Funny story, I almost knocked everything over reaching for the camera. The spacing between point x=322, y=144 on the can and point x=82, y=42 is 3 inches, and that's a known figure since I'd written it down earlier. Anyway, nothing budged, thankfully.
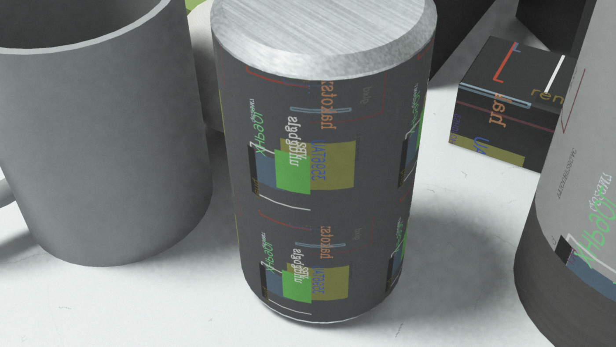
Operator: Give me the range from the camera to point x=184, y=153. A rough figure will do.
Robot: 10 inches
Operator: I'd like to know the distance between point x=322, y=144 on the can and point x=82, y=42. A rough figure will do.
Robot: 3 inches
